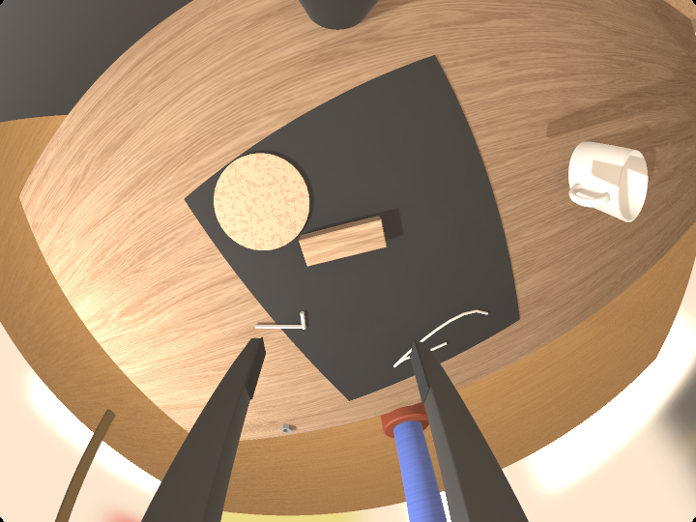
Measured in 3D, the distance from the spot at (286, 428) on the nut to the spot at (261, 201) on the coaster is 0.403 m.
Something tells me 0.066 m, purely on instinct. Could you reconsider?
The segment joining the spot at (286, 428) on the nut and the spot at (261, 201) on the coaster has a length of 0.403 m.
